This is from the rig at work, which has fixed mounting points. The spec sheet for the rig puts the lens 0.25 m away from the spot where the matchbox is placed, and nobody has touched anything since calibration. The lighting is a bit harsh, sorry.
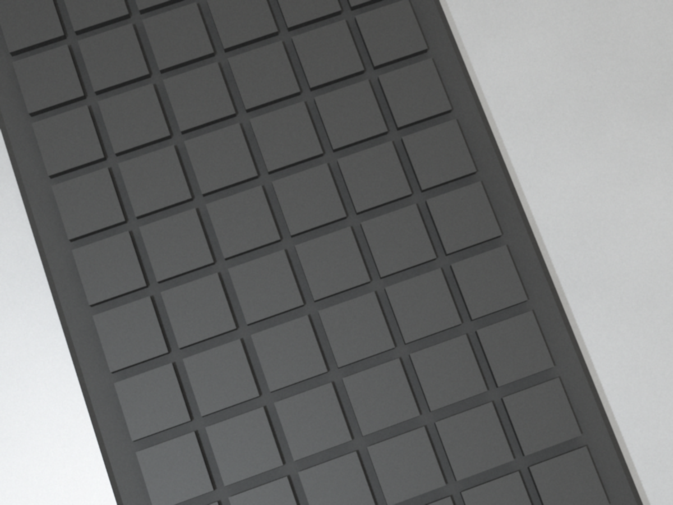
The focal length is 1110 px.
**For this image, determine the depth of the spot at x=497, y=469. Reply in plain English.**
It's about 0.292 m away.

